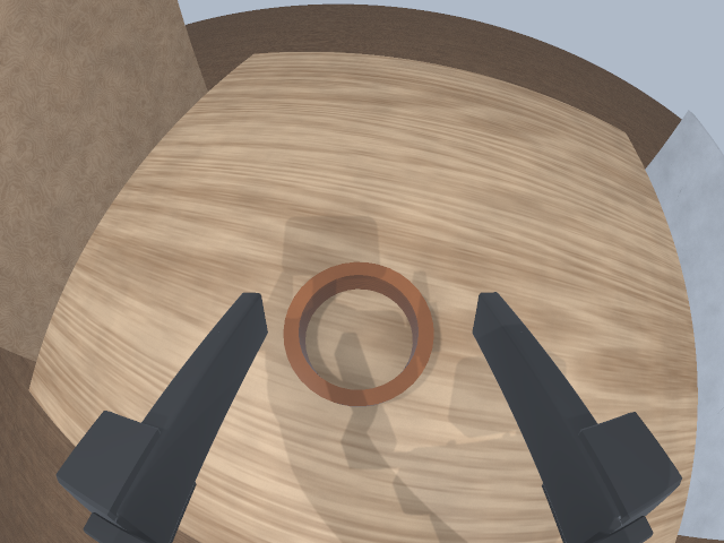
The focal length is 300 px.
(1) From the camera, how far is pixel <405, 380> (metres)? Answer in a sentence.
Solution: Measured from the camera, pixel <405, 380> is 0.17 m away.
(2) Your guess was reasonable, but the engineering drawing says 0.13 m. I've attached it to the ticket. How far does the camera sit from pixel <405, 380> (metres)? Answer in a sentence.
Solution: The camera sees pixel <405, 380> at a depth of 0.13 m.
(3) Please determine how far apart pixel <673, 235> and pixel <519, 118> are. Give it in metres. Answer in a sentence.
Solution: As the crow flies, pixel <673, 235> to pixel <519, 118> is 0.29 m.
